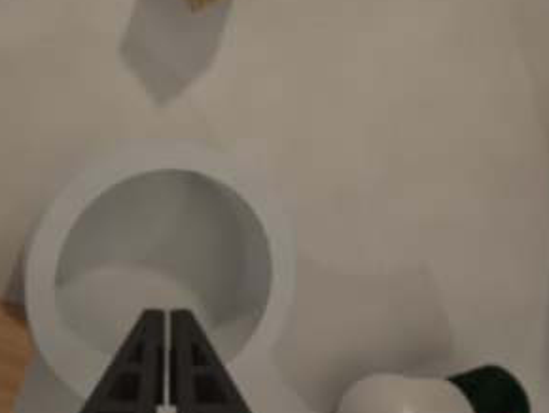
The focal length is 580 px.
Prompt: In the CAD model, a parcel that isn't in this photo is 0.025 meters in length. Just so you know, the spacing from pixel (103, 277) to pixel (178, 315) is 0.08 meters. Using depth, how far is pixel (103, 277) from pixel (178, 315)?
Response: 0.08 meters

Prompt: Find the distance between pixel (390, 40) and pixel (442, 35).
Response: 0.03 meters

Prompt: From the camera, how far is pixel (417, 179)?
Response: 0.329 meters

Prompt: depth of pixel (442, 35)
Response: 0.321 meters

